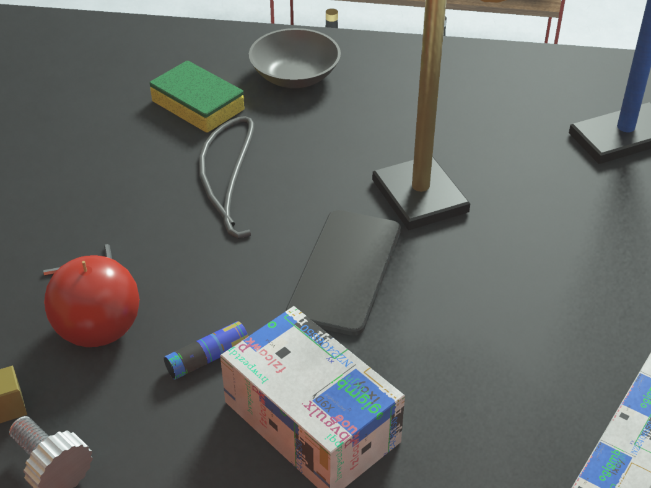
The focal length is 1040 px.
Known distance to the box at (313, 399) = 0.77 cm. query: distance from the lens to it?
Roughly 0.771m. The 0.77 cm figure must have the wrong number or unit.
